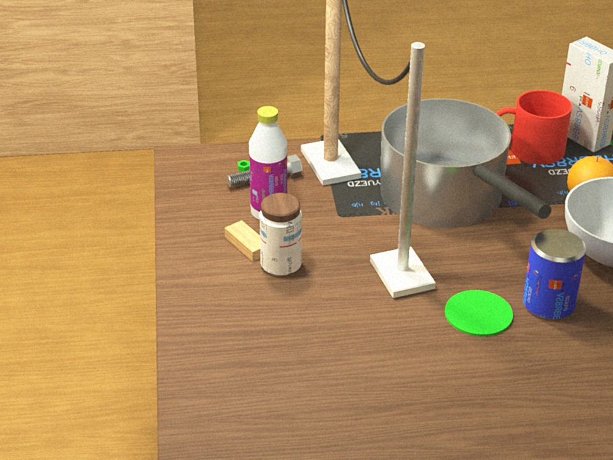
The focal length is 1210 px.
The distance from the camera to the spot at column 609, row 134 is 2.05 m.
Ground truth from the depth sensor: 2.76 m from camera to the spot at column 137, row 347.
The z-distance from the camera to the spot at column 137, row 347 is 2.76 m.
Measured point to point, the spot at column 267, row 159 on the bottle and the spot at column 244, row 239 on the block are 0.13 m apart.
